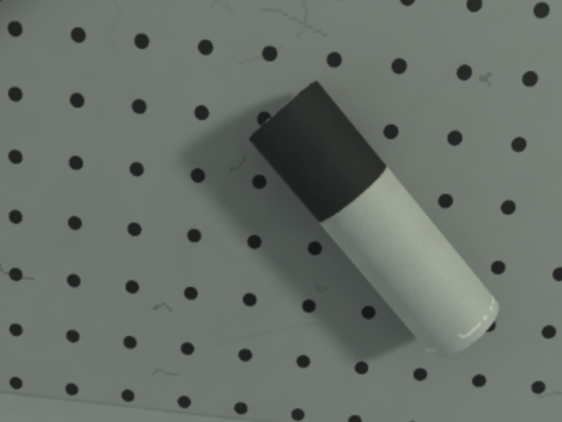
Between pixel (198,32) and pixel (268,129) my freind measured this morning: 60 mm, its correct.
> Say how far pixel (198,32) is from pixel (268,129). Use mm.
60 mm
